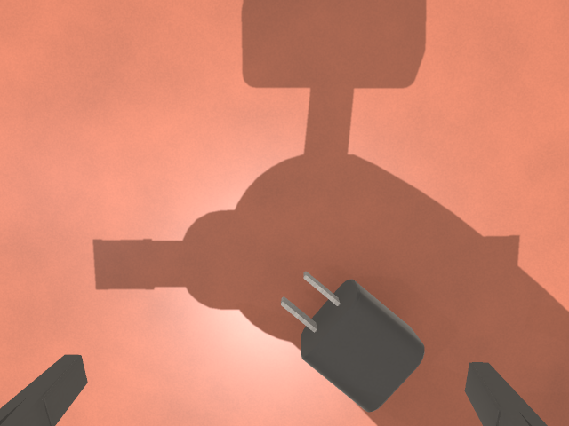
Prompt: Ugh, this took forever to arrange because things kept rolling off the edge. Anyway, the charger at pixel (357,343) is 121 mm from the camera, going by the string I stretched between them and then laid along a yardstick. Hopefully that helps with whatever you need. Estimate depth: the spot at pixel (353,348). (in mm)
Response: about 121 mm

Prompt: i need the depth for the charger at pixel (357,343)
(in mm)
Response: 121 mm

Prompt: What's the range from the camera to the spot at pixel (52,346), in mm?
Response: about 155 mm

